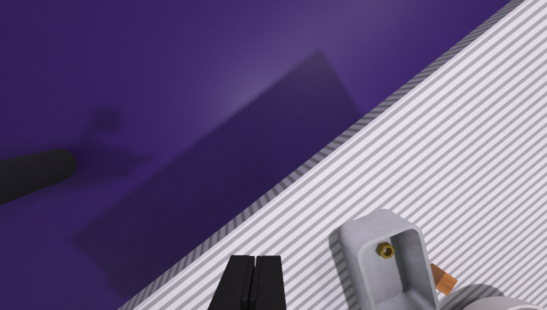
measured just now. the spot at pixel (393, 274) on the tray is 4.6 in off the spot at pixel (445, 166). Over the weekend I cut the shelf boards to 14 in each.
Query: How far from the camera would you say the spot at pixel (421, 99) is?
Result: 9.8 in.
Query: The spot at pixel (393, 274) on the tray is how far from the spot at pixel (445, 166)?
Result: 4.6 in.
